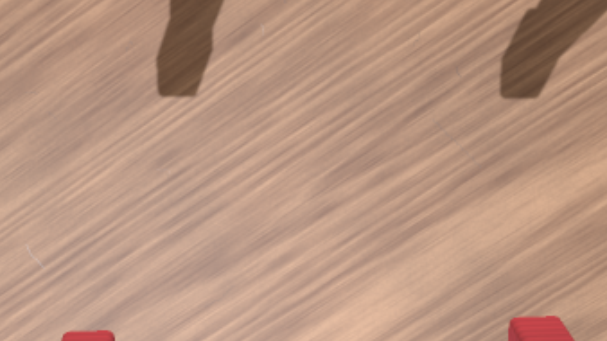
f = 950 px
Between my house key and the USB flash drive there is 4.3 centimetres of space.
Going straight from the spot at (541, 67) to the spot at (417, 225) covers 4.3 centimetres.
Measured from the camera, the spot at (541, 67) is 20.1 centimetres away.
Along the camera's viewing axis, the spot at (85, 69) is 19.9 centimetres out.
